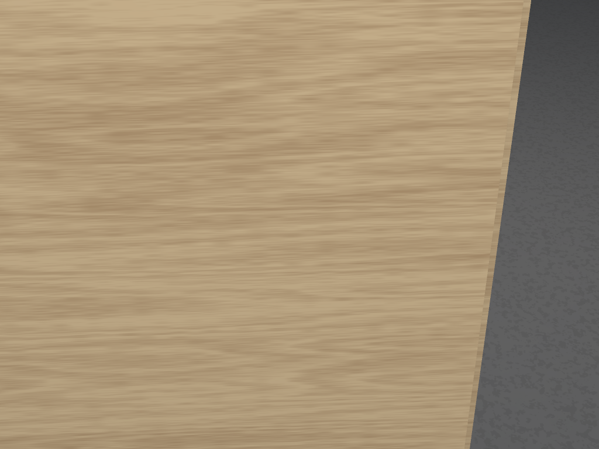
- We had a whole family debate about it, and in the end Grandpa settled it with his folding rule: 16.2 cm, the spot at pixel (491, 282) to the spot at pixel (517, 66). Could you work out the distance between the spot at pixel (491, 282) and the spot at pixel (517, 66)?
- 16.2 cm
